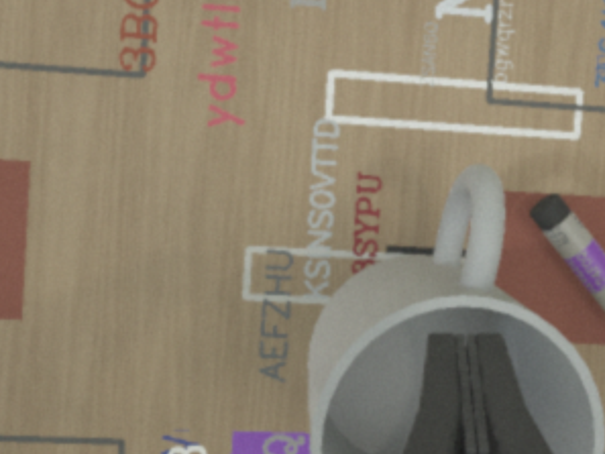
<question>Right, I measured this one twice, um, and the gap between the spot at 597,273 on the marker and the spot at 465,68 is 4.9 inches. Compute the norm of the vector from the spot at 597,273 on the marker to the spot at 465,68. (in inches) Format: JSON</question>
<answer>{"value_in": 4.9}</answer>
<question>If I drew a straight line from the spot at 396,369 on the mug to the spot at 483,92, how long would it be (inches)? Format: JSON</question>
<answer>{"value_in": 5.9}</answer>
